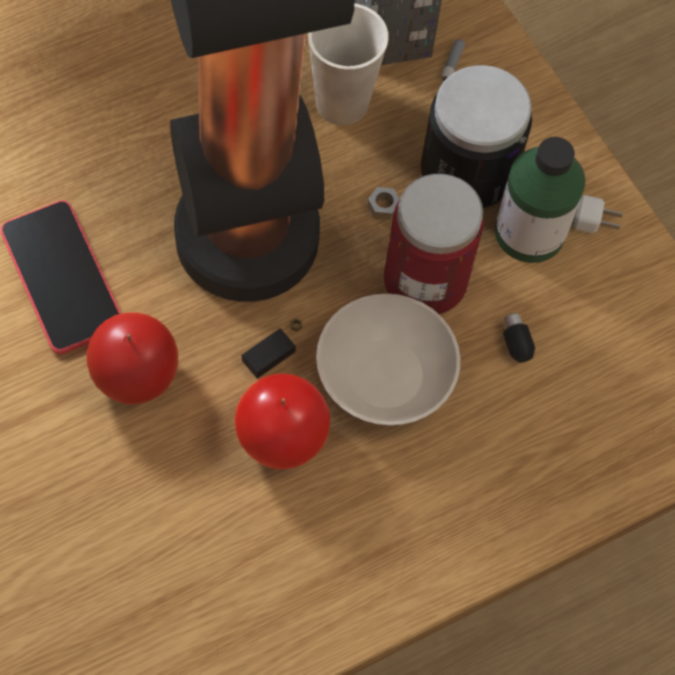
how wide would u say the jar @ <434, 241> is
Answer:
around 0.07 metres
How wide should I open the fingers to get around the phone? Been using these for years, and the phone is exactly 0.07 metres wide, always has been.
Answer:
0.07 metres
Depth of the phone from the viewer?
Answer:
around 1.44 metres
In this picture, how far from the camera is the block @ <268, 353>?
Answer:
around 1.4 metres
